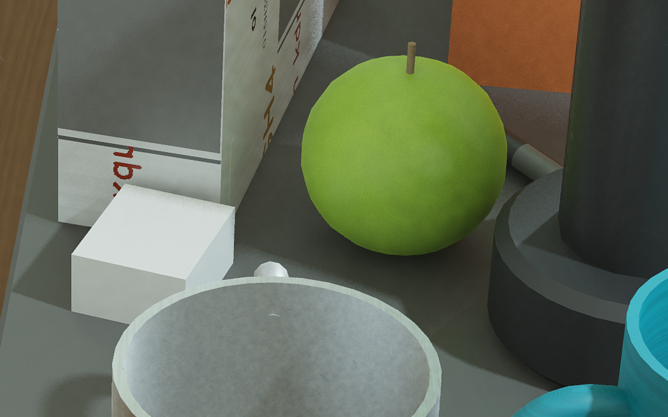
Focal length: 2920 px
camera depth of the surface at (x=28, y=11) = 244.4 cm
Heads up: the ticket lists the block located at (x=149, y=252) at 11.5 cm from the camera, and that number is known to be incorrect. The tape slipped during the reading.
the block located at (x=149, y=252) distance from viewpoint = 88.4 cm
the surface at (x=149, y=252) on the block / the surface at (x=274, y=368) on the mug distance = 10.7 cm
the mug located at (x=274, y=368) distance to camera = 78.9 cm
